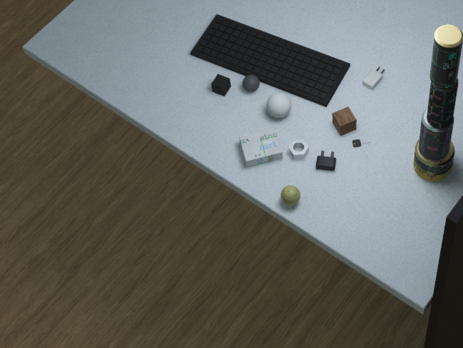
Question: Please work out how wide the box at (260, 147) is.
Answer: 0.08 meters

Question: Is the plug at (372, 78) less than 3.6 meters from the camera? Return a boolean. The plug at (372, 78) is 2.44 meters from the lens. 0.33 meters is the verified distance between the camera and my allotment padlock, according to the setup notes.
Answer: true

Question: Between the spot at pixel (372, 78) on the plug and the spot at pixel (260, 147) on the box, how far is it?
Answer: 0.33 meters

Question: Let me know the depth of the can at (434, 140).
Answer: 2.17 meters

